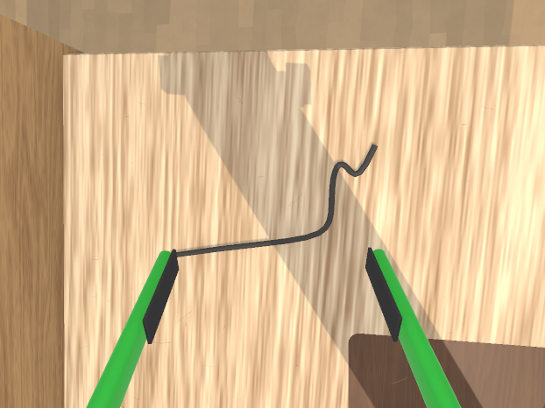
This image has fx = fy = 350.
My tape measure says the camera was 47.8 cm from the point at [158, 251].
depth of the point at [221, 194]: 45.2 cm
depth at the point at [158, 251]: 47.8 cm
